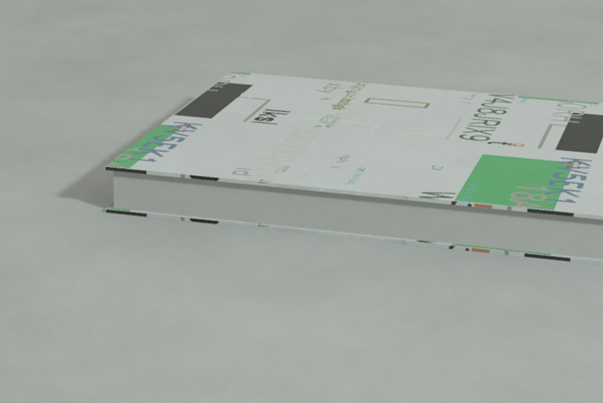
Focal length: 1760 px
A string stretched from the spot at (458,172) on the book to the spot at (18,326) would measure 5.4 inches.
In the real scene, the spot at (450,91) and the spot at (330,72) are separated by 3.4 inches, point to point.
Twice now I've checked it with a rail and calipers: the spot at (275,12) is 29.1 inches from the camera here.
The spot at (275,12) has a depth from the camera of 29.1 inches.
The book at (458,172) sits 18.7 inches from the camera.
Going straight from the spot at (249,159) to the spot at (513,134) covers 3.2 inches.
